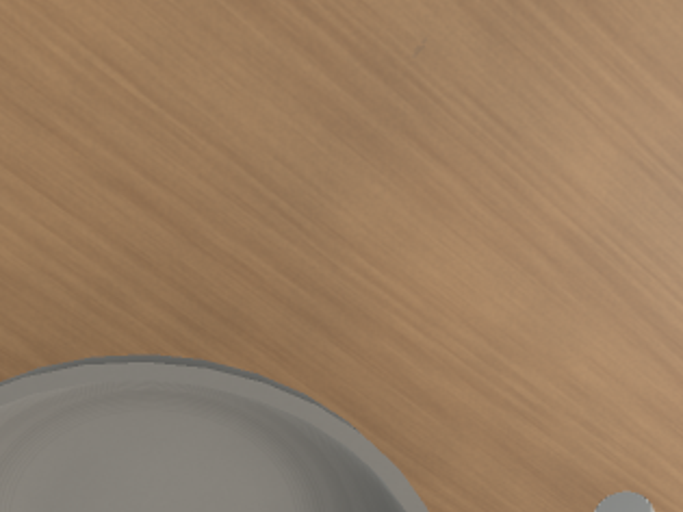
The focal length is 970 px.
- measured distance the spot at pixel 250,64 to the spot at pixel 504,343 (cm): 6.6
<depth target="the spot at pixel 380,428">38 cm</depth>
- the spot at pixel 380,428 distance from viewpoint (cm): 38
